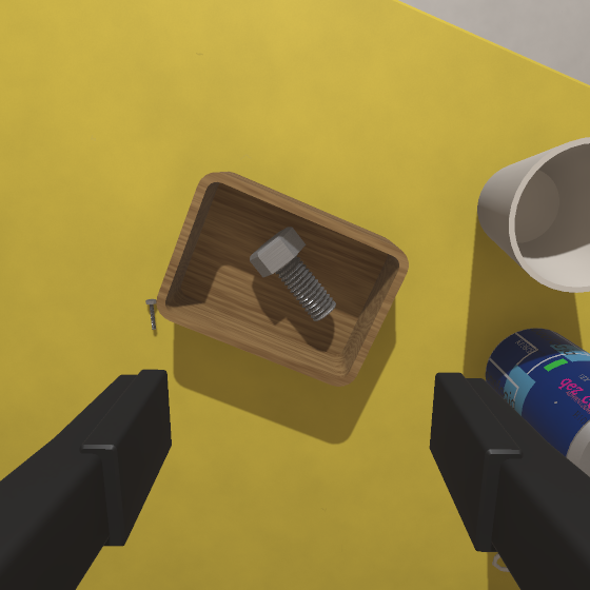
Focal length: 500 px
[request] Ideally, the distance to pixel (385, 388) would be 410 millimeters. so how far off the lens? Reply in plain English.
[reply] The range from the camera to pixel (385, 388) is 370 millimeters.
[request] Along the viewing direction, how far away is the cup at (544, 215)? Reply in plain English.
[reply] Seen from the camera, the cup at (544, 215) lies at a depth of 333 millimeters.
